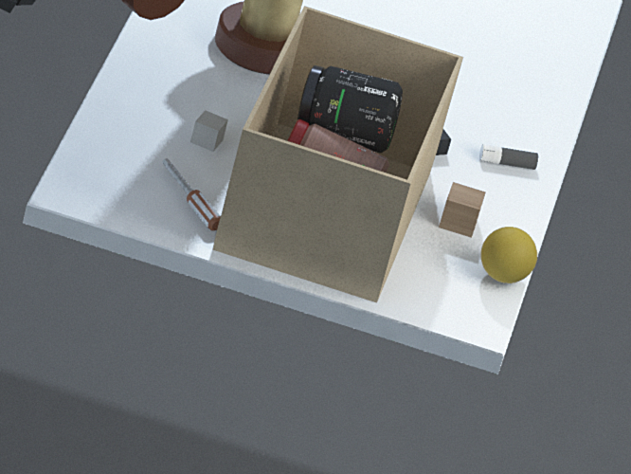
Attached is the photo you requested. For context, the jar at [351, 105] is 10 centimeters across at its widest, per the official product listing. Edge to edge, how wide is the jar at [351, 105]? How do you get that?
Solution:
Physical size = 10.0 cm, as given
So the width is 10.0 cm.
